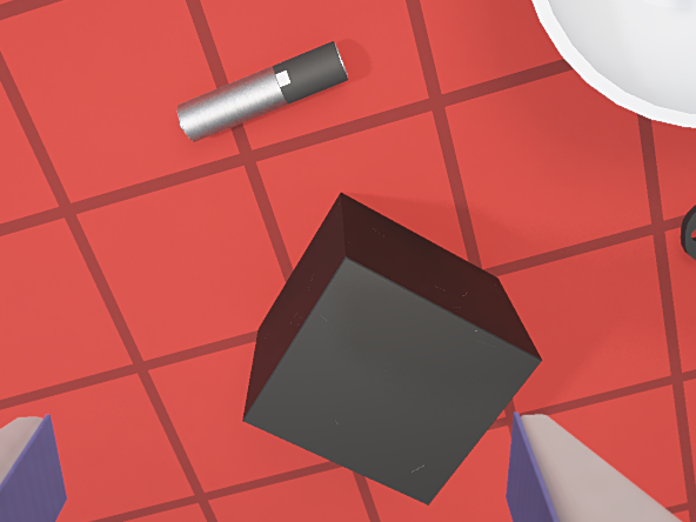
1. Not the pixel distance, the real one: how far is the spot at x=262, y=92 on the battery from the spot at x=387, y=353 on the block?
roughly 7.2 centimeters
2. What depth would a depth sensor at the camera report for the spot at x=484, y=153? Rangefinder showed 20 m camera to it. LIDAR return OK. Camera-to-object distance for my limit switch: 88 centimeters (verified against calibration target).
That 20 m doesn't fit this picture. I'd estimate 20 centimeters.
